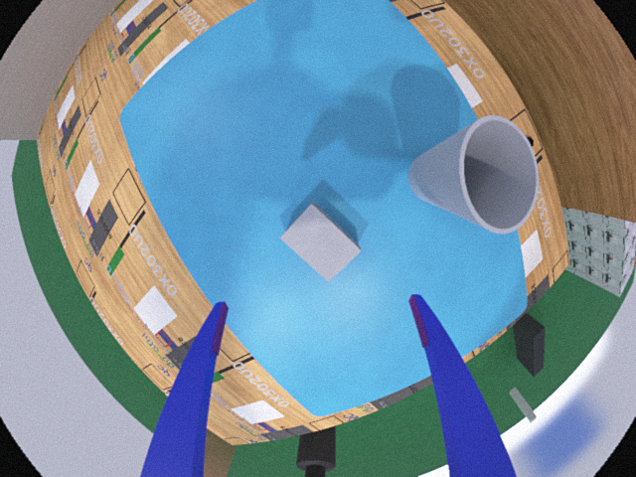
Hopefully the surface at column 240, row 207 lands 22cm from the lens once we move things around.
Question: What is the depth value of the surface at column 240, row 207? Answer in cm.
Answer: 22.4

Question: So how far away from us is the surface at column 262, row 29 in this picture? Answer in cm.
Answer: 17.7

